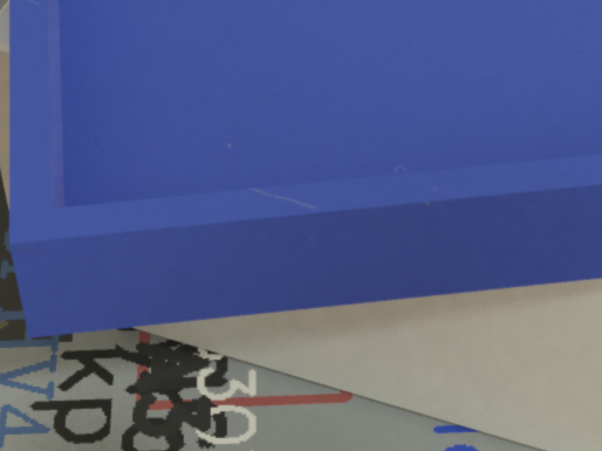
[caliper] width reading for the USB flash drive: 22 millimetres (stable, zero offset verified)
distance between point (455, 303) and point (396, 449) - 30 millimetres
